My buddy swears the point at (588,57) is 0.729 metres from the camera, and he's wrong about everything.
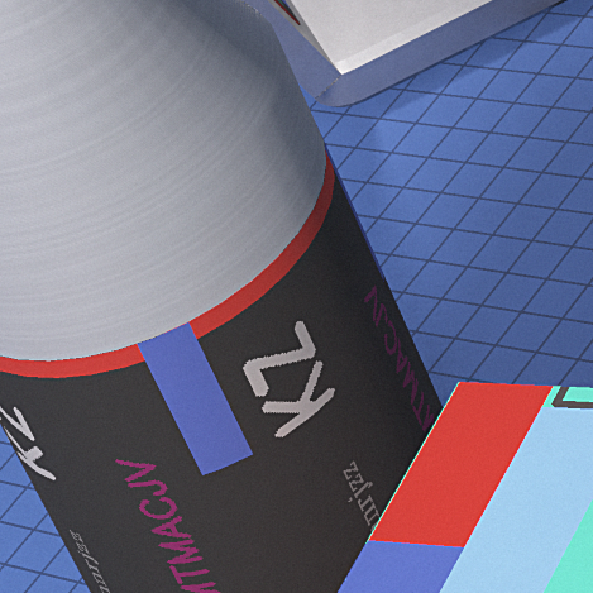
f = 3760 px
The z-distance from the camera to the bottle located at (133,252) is 0.564 metres.
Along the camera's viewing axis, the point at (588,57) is 0.808 metres out.
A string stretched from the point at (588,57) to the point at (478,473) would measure 0.383 metres.
